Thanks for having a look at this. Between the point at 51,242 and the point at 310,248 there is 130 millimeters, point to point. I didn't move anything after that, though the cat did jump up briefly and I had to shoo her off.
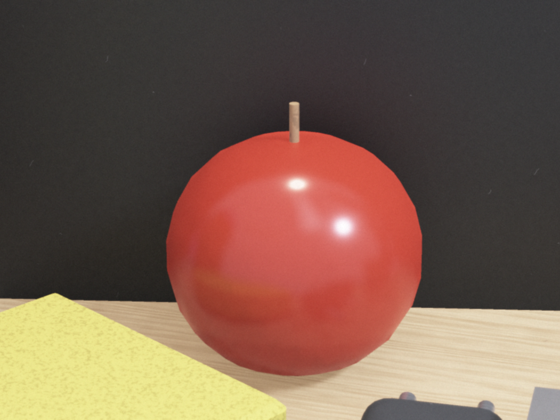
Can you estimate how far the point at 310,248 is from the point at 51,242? 130 millimeters
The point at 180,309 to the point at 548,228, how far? 136 millimeters
